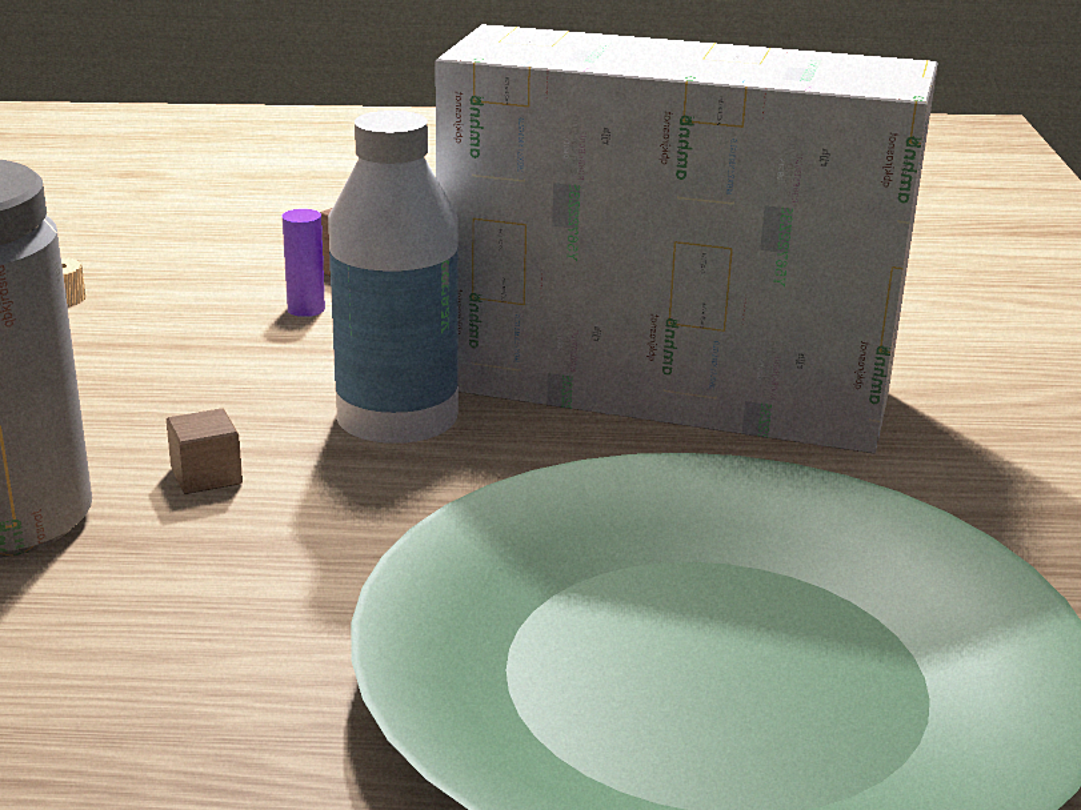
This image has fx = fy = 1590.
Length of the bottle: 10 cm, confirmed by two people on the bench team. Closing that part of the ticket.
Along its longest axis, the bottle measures 10 cm.
